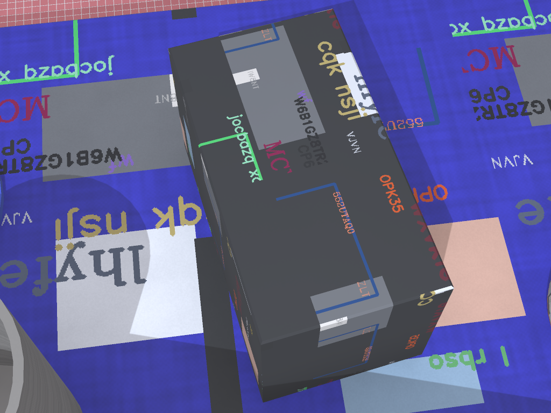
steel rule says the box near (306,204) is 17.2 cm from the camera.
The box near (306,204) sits 17.2 cm from the camera.
